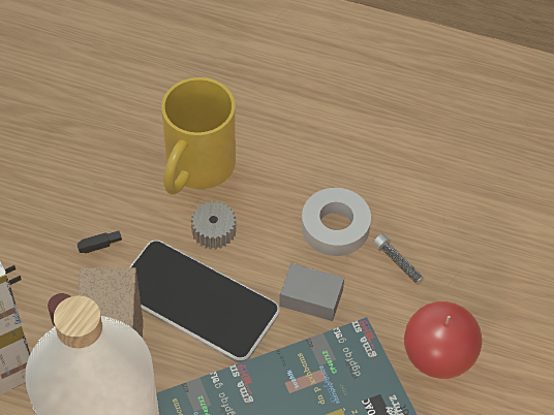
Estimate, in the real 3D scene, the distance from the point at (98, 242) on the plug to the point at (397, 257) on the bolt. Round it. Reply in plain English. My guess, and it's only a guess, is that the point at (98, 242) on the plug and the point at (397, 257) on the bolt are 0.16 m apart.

My estimate is 0.28 m.

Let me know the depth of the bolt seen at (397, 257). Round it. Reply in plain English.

The bolt seen at (397, 257) sits about 1.23 m away.

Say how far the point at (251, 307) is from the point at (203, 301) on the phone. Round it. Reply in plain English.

Straight line: 0.04 m.

